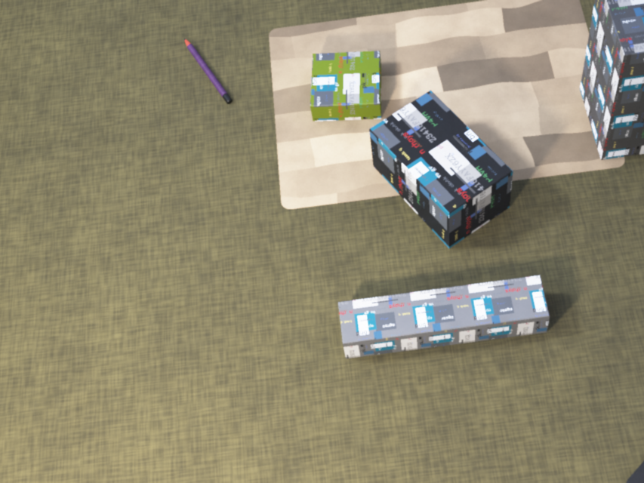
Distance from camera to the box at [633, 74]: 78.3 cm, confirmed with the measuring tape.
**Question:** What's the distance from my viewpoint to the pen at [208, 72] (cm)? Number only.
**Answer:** 96.8

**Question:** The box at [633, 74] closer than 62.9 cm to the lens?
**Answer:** no

